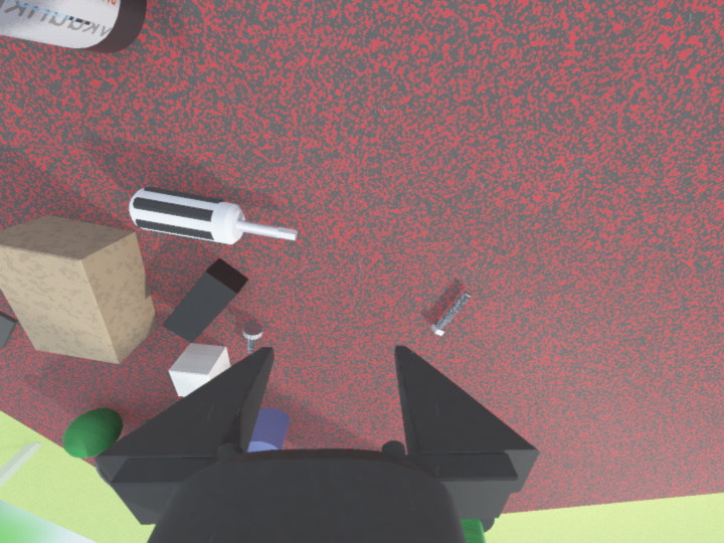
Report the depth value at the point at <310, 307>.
~20.9 centimeters
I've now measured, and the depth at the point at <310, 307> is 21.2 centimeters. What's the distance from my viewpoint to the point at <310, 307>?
21.2 centimeters
